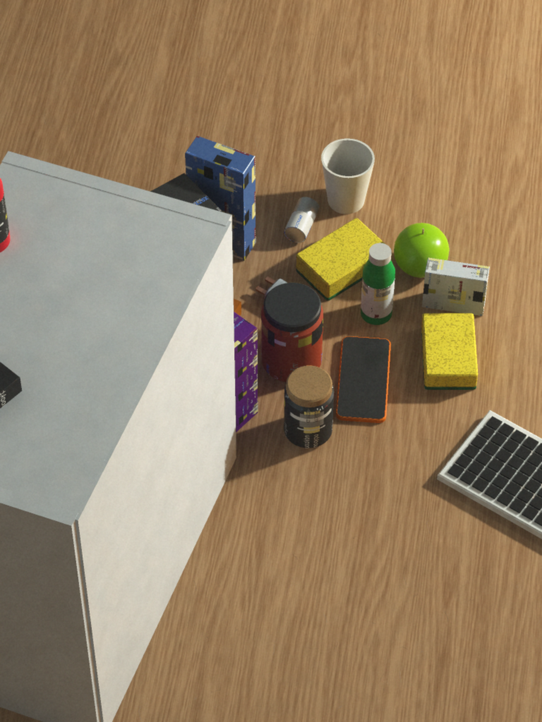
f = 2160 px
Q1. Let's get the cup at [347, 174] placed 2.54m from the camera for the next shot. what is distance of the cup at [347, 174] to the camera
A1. 3.15m.

